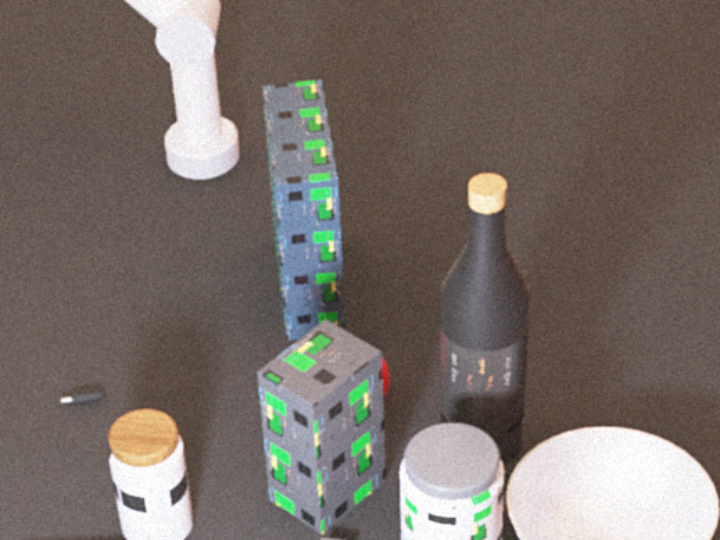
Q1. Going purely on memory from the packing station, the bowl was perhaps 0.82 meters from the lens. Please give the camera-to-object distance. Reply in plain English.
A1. Depth: 1.62 meters.

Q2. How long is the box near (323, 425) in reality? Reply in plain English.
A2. 0.19 meters, roughly.

